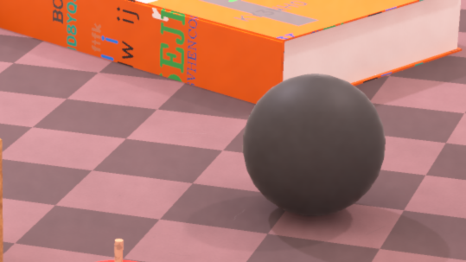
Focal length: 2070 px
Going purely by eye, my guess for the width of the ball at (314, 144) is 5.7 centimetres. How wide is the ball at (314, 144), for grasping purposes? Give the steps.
Distance from the camera: about 81.9 cm
Edge pixels: (243, 144), (385, 144)
Span in pixels = 385 - 243 = 142 px
Physical span = distance from the camera * span in pixels / focal length = 81.9 * 142 / 2070 = 5.6 cm
